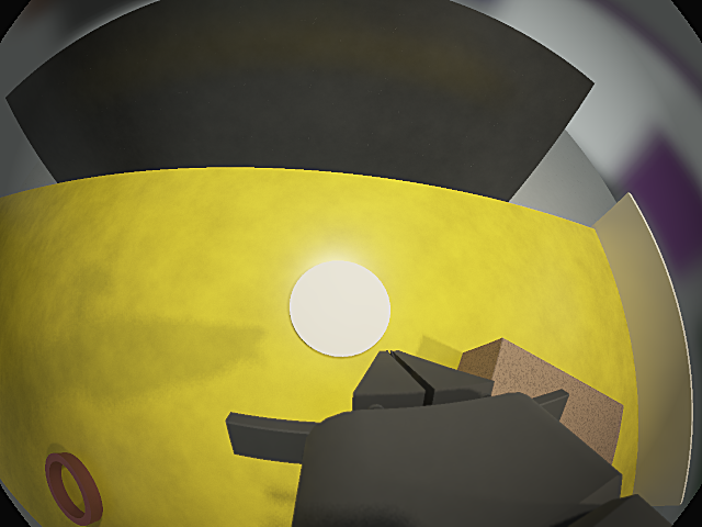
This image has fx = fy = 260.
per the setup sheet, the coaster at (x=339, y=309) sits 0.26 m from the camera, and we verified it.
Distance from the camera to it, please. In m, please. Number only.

0.26

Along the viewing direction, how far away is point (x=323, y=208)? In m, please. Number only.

0.324

